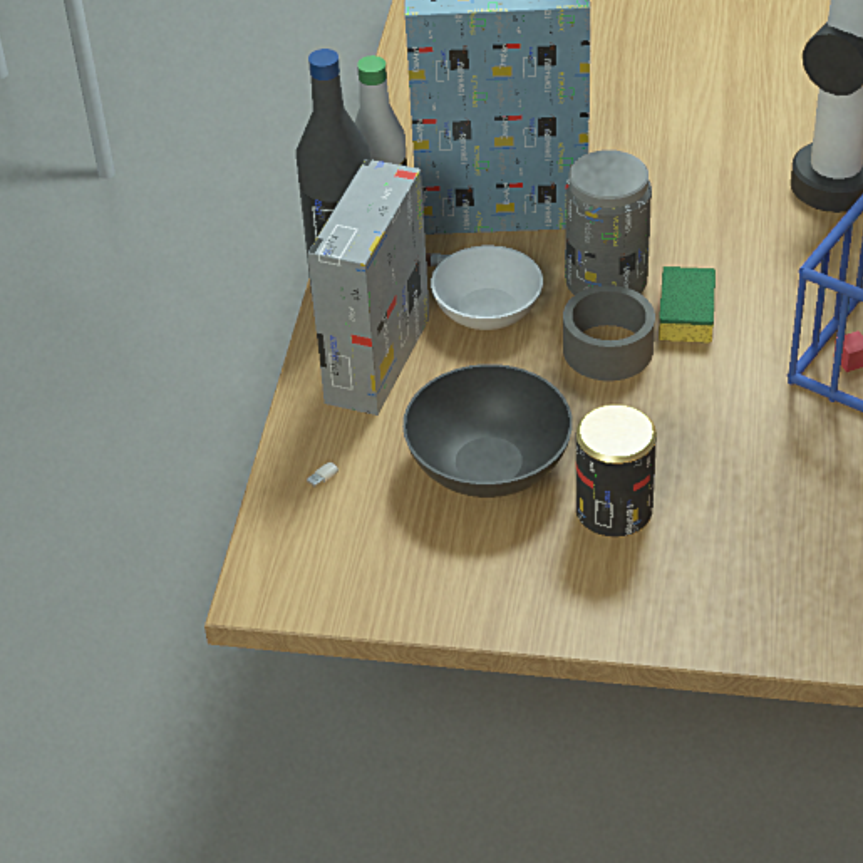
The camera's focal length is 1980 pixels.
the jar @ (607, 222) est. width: 0.3 feet
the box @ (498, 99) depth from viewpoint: 6.8 feet
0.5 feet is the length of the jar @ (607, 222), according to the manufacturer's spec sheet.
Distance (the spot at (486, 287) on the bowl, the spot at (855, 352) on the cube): 1.4 feet
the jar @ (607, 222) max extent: 0.5 feet
